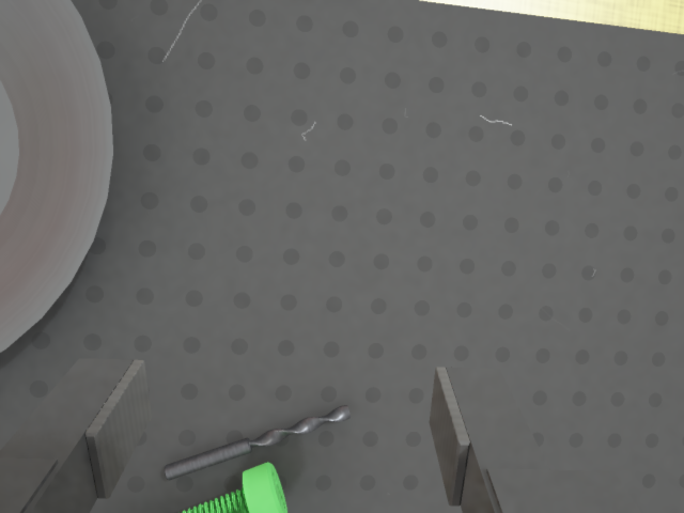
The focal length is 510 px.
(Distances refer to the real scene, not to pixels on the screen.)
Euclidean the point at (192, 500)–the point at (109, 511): 32 mm
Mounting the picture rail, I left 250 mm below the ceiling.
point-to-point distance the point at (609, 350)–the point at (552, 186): 79 mm
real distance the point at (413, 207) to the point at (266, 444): 114 mm
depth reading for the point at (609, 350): 230 mm
